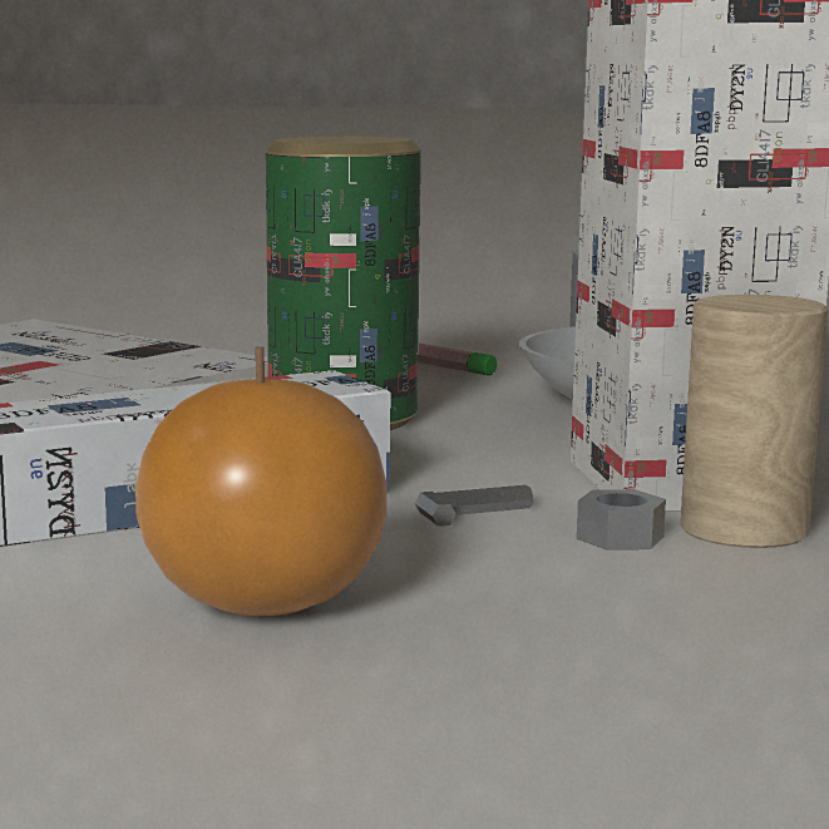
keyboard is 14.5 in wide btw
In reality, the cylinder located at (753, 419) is 1.6 in wide.
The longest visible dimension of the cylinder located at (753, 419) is 3.2 in.
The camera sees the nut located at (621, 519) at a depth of 20.9 in.
